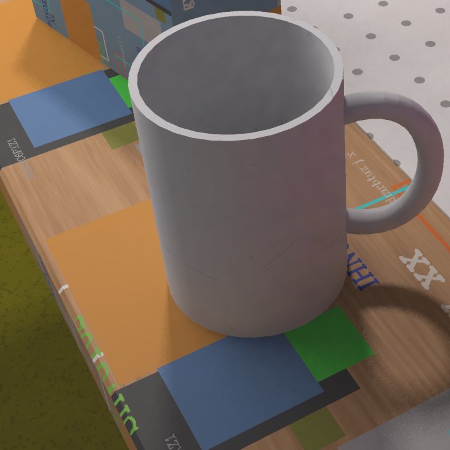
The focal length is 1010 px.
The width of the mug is 10.5cm.
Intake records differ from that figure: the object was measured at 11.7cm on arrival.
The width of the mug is 11.7cm.
